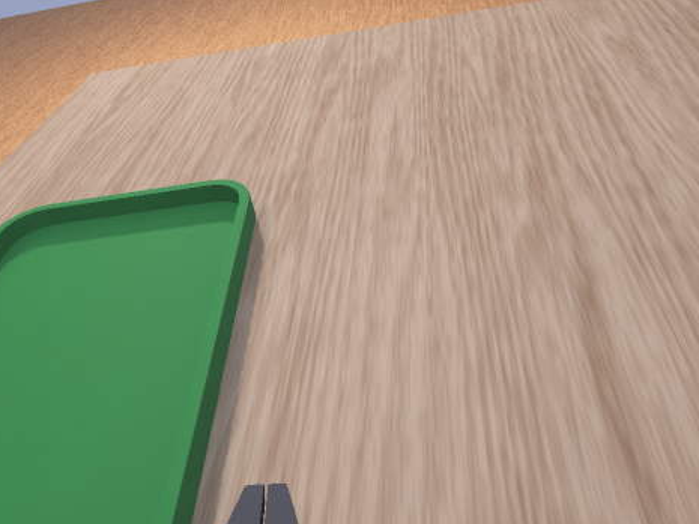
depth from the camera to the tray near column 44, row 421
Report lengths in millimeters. Approx. 246mm.
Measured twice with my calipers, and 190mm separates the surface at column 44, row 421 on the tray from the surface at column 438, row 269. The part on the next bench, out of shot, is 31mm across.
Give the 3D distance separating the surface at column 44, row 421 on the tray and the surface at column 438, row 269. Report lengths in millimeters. 190mm.
